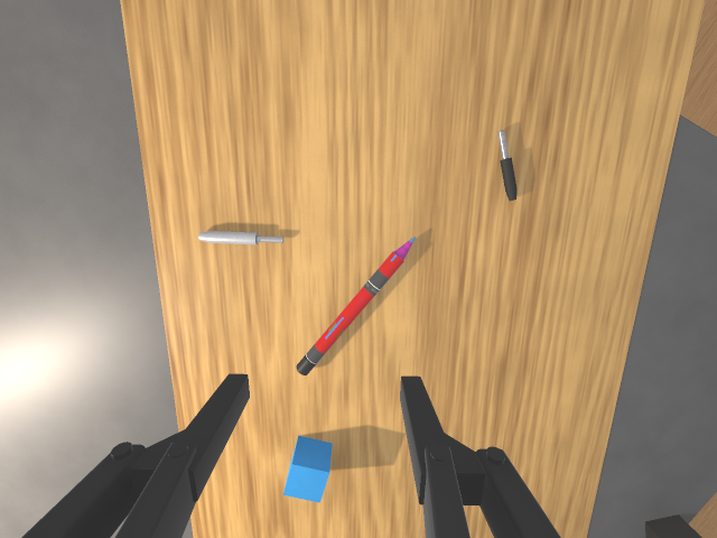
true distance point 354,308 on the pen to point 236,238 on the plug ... 9.2 cm
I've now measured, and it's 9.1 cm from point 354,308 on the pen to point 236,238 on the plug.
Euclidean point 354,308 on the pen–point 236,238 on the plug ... 9.1 cm
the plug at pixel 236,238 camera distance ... 20.9 cm
